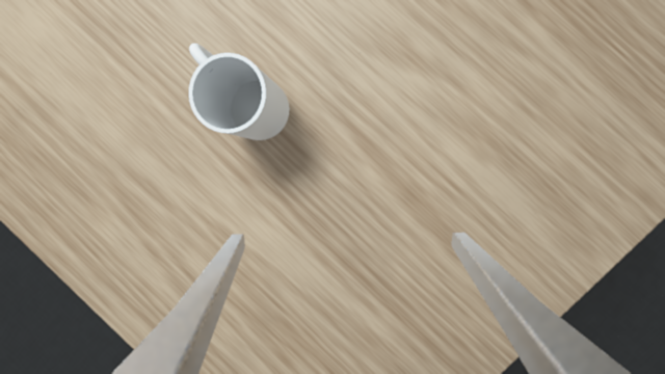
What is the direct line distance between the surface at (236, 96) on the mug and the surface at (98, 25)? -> roughly 184 millimetres
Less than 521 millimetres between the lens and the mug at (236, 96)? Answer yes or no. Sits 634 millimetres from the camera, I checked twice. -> no
